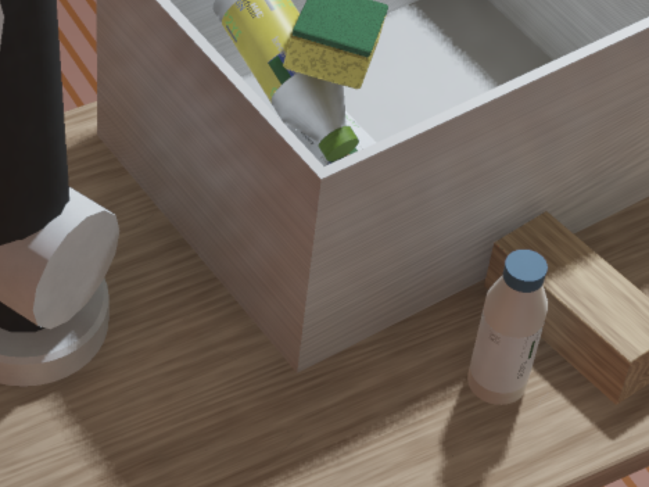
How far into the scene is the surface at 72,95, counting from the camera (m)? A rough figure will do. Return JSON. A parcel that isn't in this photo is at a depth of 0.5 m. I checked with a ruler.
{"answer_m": 2.9}
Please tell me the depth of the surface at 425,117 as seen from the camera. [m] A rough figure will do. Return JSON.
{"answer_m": 1.7}
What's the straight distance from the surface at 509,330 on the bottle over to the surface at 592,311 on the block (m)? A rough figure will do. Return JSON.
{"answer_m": 0.1}
